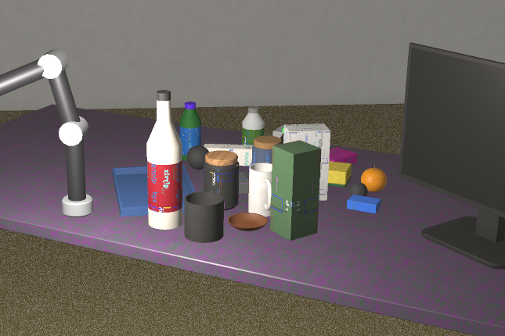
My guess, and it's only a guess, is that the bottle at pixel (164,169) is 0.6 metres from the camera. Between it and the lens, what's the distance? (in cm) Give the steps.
True span ≈ 30.7 cm
Edge pixels: (163, 90), (165, 229)
Span in the image = √((165 − 163)² + (229 − 90)²) = 139 px
Focal length ≈ 890 px
Depth = focal length × true span / span in the image = 890 × 30.7 / 139 = 196.6 cm
